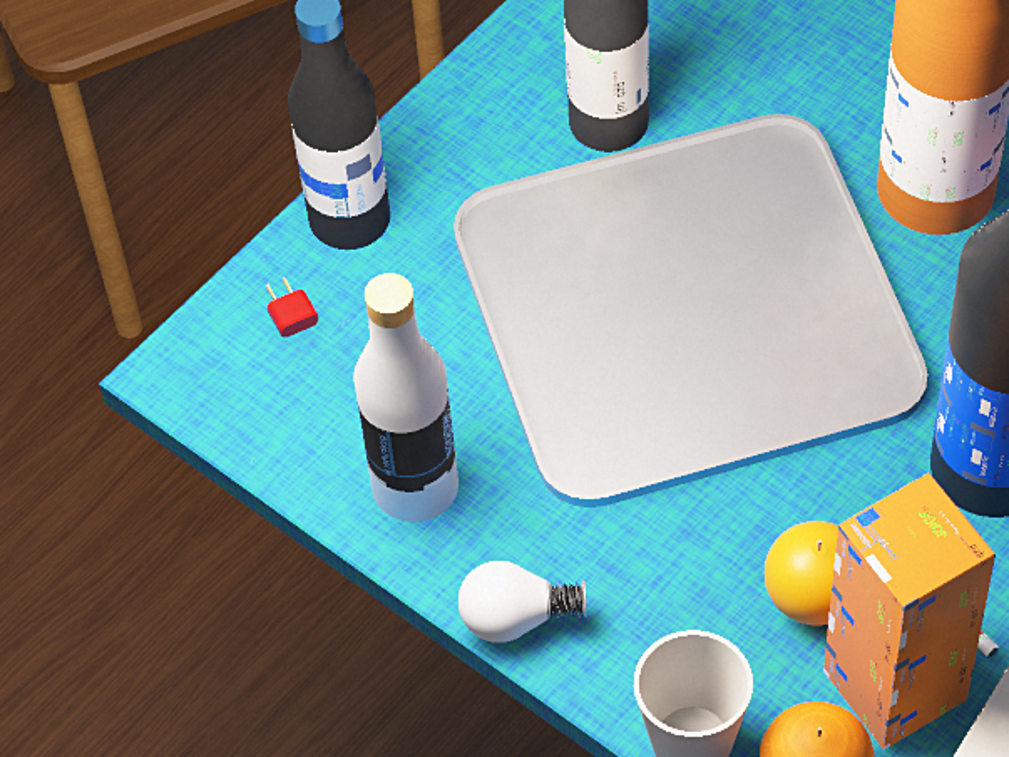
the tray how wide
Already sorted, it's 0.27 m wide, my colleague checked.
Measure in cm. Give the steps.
Real size = 27.0 cm (as stated)
There's nothing to calculate: the width is 27.0 cm.
